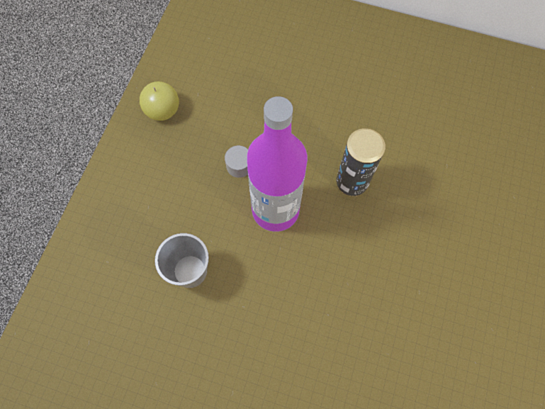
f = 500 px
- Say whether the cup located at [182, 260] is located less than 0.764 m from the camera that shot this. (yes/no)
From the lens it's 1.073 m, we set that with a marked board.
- no
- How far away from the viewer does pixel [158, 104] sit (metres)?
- The distance between the lens and pixel [158, 104] is 1.13 m.
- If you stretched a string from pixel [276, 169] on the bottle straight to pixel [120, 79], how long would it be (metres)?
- The distance from pixel [276, 169] on the bottle to pixel [120, 79] is 2.042 m.
